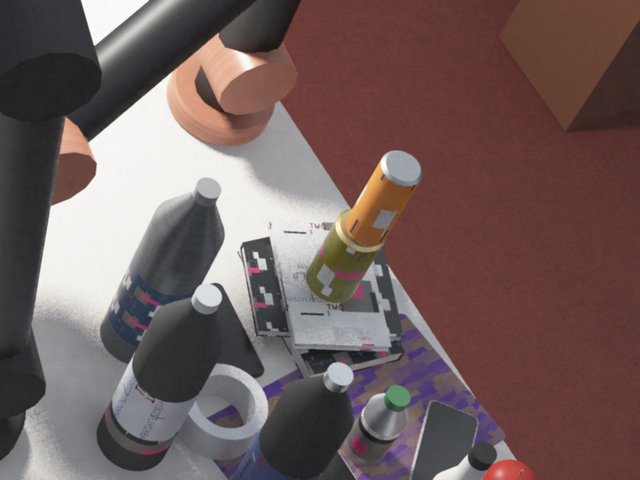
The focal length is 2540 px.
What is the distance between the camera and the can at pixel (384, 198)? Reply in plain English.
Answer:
The camera is 3.04 meters from the can at pixel (384, 198).
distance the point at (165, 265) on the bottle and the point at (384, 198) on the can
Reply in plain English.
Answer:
Approximately 0.28 meters.
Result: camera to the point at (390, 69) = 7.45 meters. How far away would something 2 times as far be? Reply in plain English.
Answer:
Going by the figure you gave, it's 14.9 meters.
